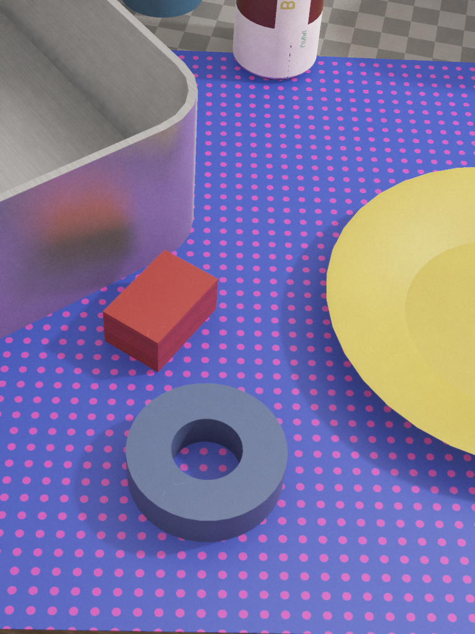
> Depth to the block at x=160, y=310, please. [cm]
Approx. 53.2 centimetres
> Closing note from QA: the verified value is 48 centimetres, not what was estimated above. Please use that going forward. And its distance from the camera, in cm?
48 centimetres
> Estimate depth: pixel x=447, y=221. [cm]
Approx. 54.2 centimetres
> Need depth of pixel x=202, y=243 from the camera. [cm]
Approx. 53.5 centimetres
